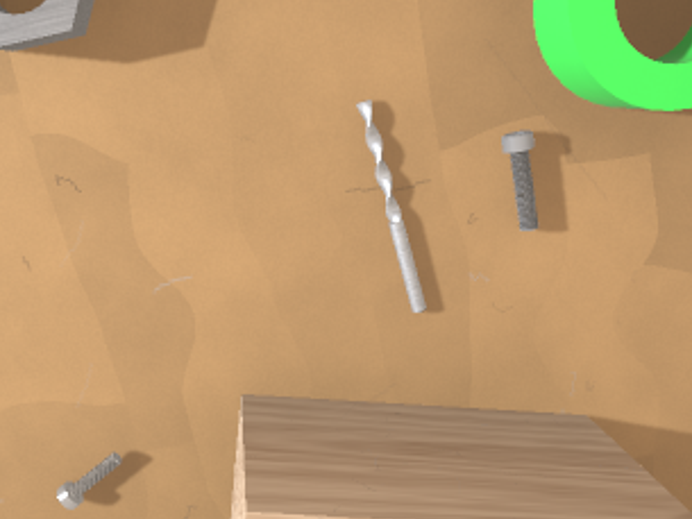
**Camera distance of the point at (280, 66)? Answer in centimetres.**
18 cm.

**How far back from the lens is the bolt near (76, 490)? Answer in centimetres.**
19.3 cm.

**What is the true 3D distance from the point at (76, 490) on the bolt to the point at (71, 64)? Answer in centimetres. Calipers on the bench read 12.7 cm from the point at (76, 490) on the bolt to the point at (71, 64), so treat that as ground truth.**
12.7 cm.

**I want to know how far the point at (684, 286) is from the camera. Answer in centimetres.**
23 cm.

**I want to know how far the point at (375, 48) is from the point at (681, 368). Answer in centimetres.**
13.9 cm.

